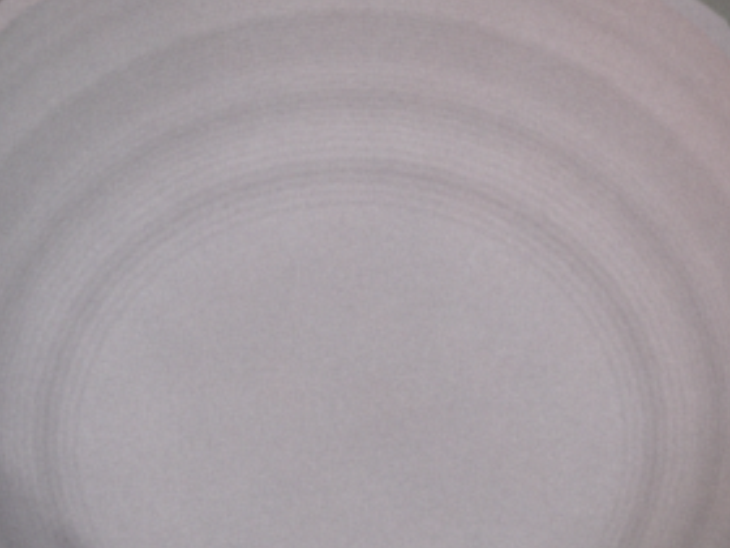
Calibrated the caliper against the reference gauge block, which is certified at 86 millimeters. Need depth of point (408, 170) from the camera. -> 706 millimeters.
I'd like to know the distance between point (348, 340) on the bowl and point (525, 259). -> 25 millimeters.
